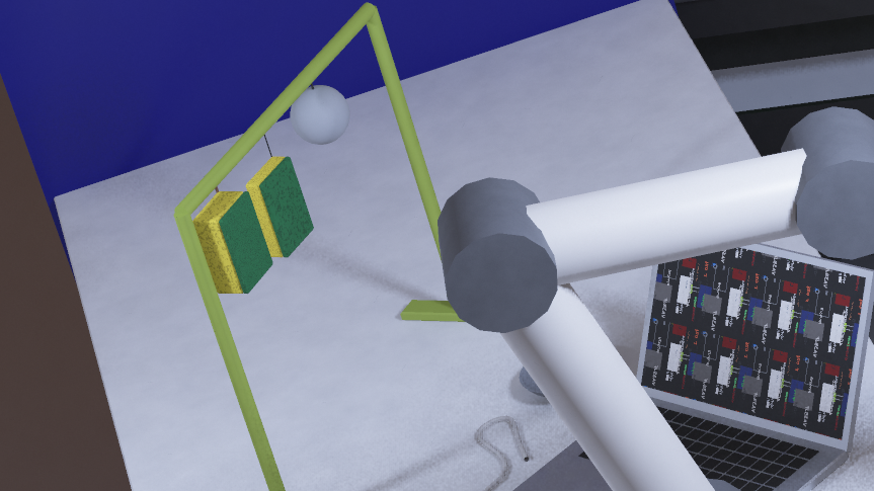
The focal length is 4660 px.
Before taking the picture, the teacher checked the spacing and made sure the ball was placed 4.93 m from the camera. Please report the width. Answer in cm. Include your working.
Depth = 493.0 cm (from the question)
Edges: (300, 97), (341, 134)
Size in pixels = sqrt((341 - 300)^2 + (134 - 97)^2) = 55 px
Real size = depth * size in pixels / focal length = 493.0 * 55 / 4660 = 5.8 cm
